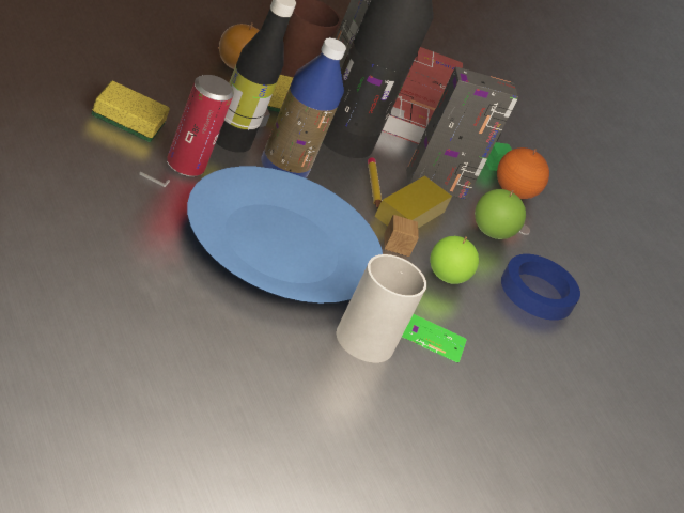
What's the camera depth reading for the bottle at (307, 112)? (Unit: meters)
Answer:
2.12
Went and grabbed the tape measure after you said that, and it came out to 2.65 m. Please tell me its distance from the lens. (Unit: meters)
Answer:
2.65
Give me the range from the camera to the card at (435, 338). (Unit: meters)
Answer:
2.54
